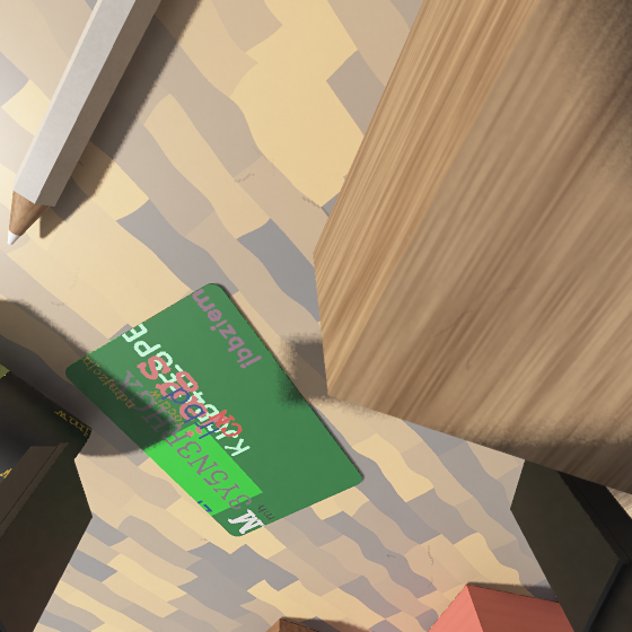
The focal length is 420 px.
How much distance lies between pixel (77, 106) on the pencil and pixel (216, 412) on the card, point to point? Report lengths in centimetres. 9 cm
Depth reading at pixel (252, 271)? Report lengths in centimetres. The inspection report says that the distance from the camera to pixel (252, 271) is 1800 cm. That 1800 cm doesn't fit this picture. I'd estimate 11 cm.
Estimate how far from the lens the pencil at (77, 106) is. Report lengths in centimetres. 8 cm
